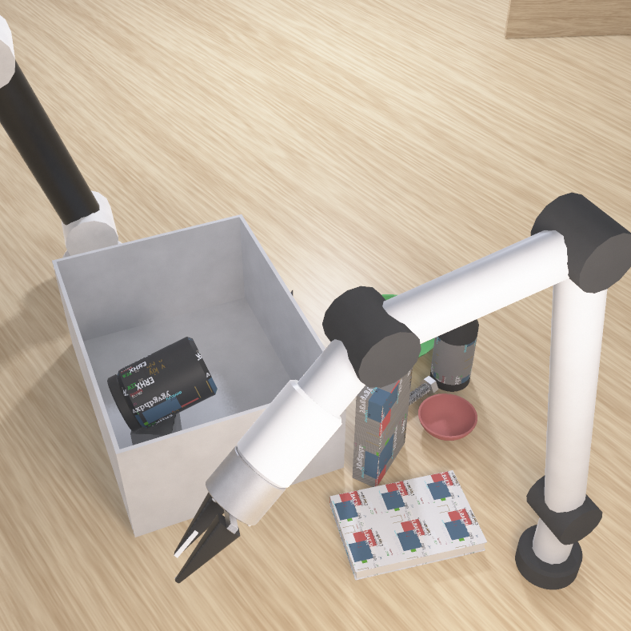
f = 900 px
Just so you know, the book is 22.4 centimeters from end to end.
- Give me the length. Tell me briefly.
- 22.4 centimeters.
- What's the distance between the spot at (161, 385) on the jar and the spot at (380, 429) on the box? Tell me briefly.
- Straight line: 36.9 centimeters.
